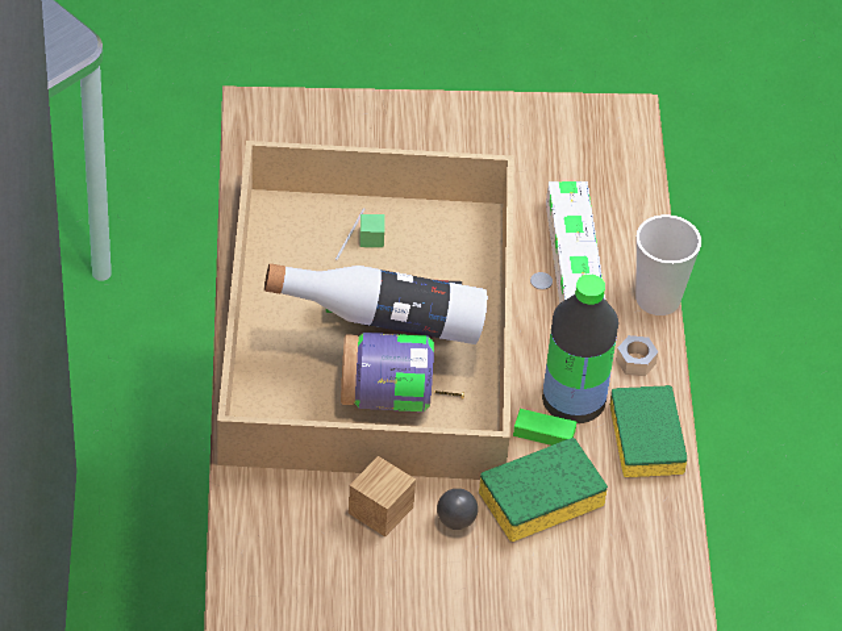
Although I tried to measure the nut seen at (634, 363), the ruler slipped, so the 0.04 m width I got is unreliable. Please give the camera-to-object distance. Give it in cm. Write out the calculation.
Real span ≈ 4.3 cm
Opposite edges: (617, 353), (657, 357)
Apparent span = √((657 - 617)² + (357 - 353)²) = 40 px
Focal length ≈ 2760 px
Distance from the camera = focal length × real span / apparent span = 2760 × 4.3 / 40 = 296.7 cm
